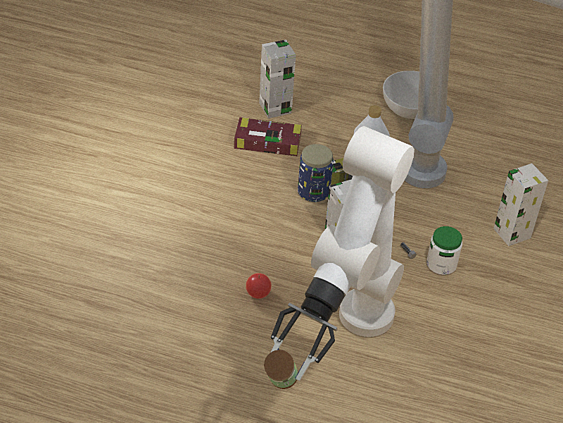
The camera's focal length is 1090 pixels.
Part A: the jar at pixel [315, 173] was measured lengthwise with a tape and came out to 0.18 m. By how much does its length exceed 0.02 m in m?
0.16

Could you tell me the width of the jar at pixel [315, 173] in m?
0.1

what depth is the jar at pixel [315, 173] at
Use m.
3.28

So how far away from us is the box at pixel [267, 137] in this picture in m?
3.51

